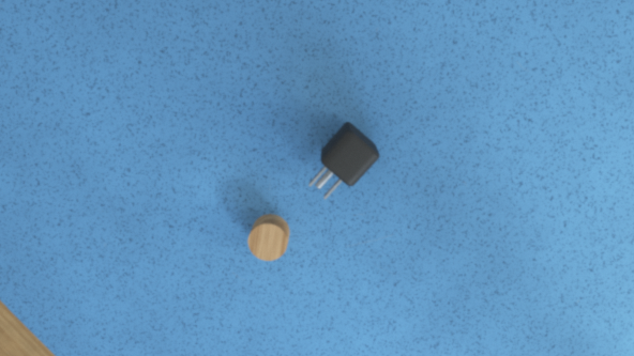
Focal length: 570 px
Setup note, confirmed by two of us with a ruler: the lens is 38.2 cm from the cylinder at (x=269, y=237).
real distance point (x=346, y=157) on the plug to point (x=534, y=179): 13.6 cm
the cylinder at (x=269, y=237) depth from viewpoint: 38.2 cm
